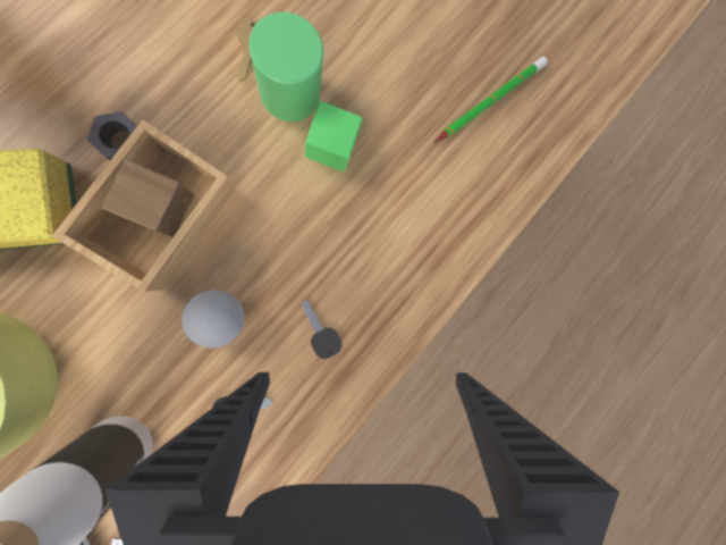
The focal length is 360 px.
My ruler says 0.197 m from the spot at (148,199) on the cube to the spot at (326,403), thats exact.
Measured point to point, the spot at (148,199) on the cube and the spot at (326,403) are 0.197 m apart.
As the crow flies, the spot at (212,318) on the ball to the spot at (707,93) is 2.085 m.
